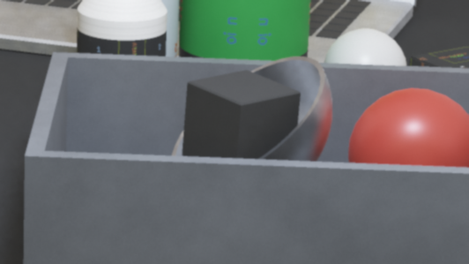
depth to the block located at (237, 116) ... 132 cm
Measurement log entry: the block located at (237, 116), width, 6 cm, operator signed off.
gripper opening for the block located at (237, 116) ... 6 cm
